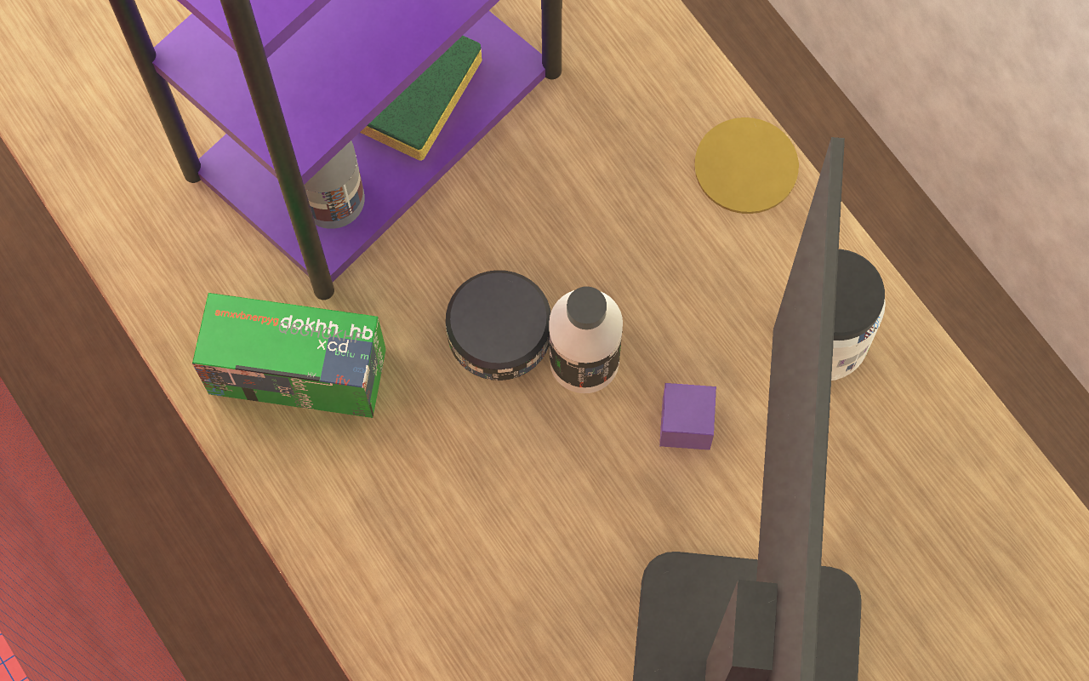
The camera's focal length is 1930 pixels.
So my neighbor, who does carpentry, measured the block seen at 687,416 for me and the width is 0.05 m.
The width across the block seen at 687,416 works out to 0.05 m.
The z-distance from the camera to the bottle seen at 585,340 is 1.78 m.
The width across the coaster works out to 0.11 m.
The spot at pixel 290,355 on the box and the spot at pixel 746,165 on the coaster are 0.51 m apart.
